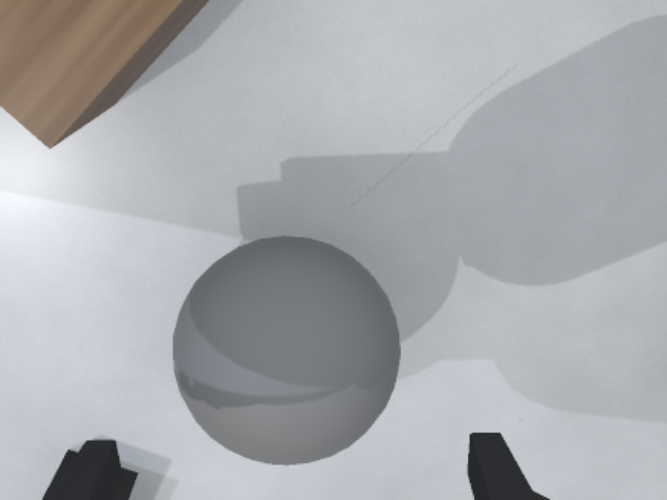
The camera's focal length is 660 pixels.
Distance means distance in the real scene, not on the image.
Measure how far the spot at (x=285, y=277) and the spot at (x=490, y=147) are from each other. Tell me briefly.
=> Estimated: 6.9 centimeters.
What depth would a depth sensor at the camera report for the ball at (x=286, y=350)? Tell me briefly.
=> Estimated at 13.9 centimeters.
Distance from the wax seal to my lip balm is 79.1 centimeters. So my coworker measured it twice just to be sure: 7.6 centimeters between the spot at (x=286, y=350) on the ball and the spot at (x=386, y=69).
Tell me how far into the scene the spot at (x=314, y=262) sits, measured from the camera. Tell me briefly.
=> 15 centimeters from the camera.
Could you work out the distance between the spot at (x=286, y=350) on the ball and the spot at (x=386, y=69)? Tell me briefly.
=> 7.6 centimeters
